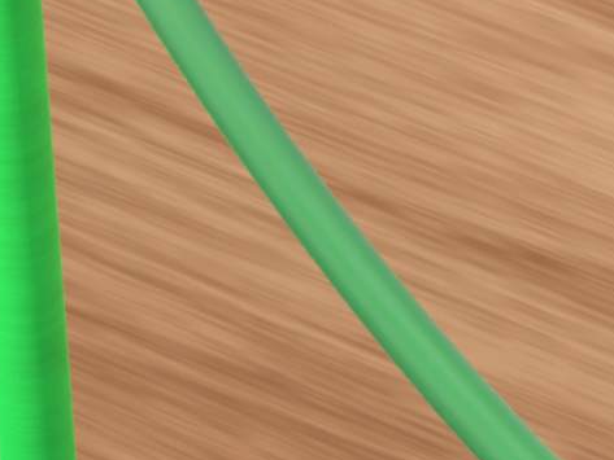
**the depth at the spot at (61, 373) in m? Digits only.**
0.899

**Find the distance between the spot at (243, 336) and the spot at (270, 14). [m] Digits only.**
0.123

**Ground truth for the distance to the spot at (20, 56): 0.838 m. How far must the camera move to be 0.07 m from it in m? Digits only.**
0.768

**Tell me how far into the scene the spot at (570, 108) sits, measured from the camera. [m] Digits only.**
1.087

